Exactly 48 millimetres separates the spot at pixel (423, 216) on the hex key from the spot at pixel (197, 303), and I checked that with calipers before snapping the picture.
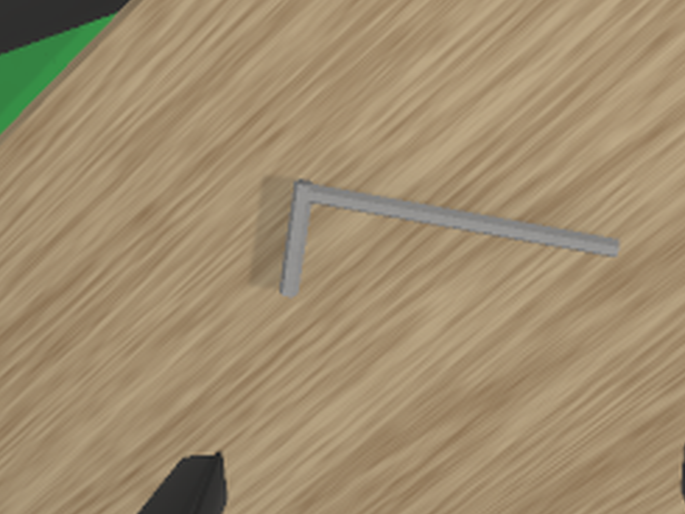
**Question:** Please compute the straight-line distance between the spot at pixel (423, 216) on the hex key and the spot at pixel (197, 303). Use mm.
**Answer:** 48 millimetres

